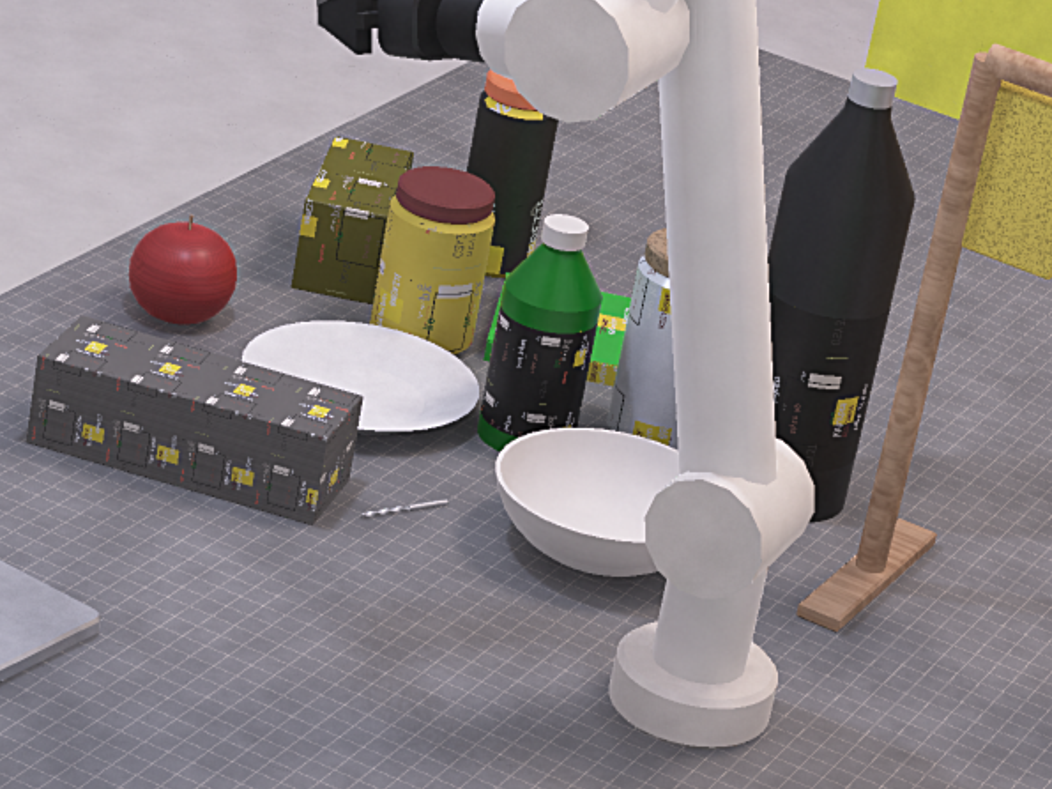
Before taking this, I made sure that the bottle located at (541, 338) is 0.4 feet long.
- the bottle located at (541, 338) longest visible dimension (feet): 0.4
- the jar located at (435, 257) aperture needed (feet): 0.2
